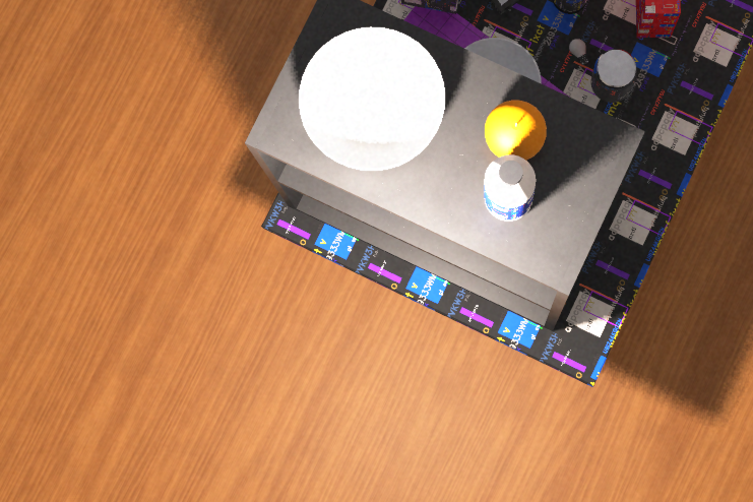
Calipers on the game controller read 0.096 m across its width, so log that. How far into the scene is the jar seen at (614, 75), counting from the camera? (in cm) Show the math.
Actual span ≈ 6.8 cm
Endpoints: (594, 68), (633, 82)
Apparent span = sqrt((633 - 594)^2 + (82 - 68)^2) = 41 px
Focal length ≈ 1840 px
Distance = focal length * actual span / apparent span = 1840 * 6.8 / 41 = 305.2 cm
